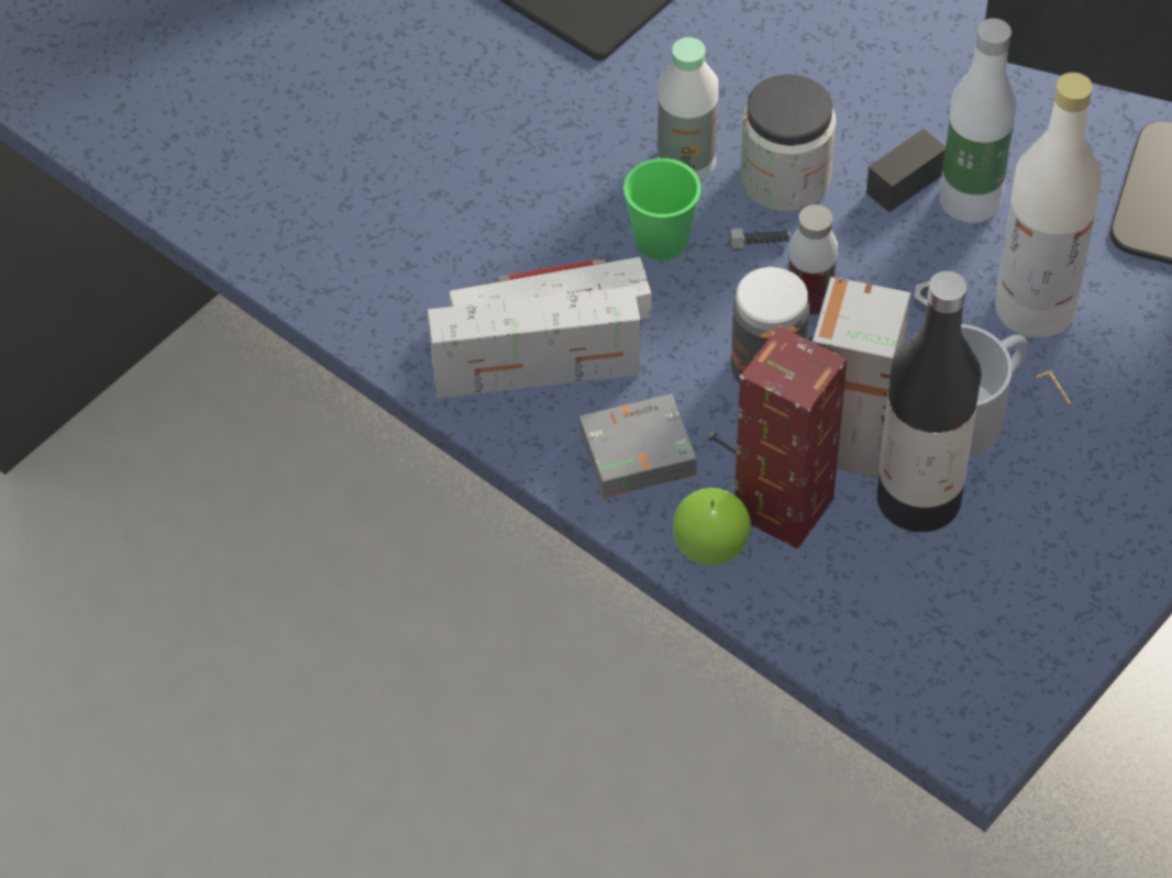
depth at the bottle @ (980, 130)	270 cm
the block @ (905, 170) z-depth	279 cm
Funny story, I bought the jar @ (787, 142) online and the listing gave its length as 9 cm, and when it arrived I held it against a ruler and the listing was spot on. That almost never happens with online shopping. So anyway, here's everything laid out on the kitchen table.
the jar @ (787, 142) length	9 cm
